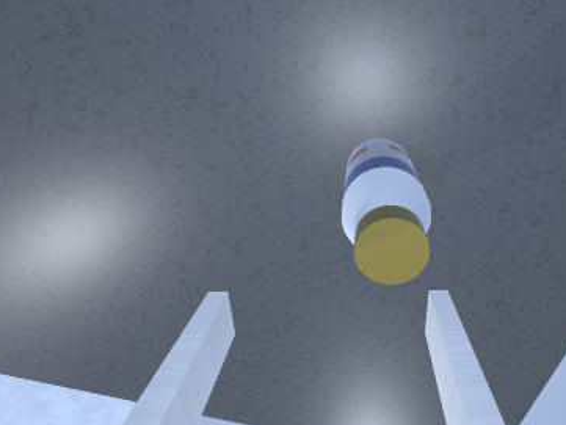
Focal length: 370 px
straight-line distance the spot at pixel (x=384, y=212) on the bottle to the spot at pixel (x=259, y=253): 15.7 centimetres
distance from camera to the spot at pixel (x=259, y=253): 28.4 centimetres
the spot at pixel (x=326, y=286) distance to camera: 28.5 centimetres
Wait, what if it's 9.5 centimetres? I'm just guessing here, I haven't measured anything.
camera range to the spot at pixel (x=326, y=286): 28.5 centimetres
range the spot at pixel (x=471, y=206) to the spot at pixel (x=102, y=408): 139.9 centimetres
